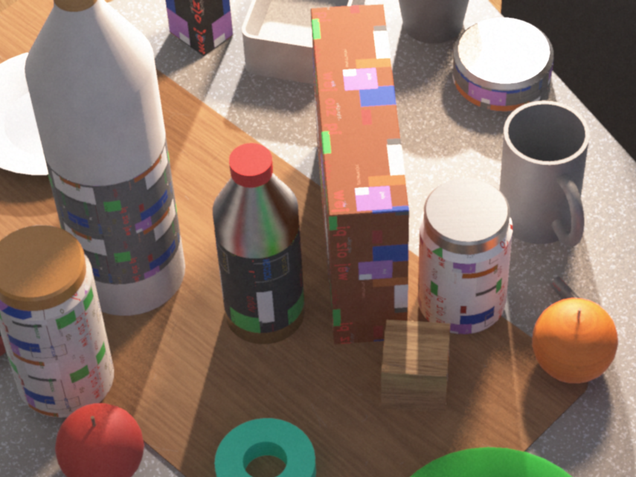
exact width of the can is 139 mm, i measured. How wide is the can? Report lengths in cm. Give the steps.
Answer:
True size: about 13.9 cm (from the question)
There's nothing to calculate: the width is 13.9 cm.
